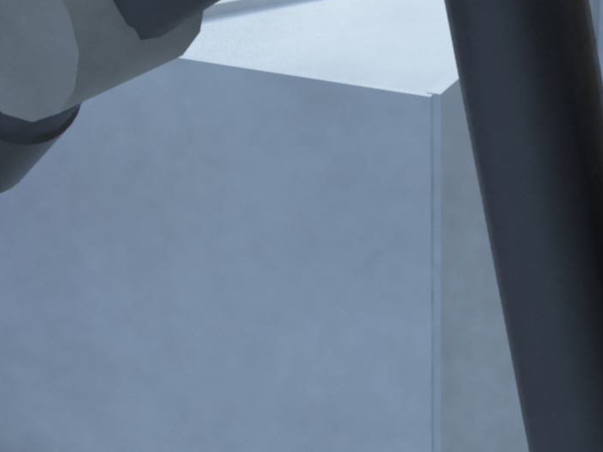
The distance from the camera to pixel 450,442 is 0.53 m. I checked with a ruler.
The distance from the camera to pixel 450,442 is 0.53 m.
